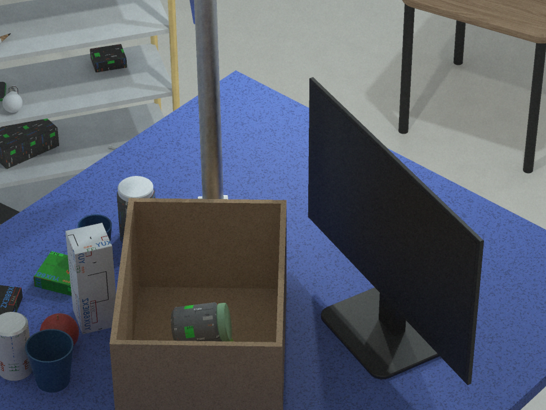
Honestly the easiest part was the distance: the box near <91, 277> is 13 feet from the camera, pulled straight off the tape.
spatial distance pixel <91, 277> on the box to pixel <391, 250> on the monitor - 2.1 feet.
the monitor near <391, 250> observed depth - 12.7 feet.
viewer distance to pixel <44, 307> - 13.5 feet.
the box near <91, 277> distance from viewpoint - 13 feet.
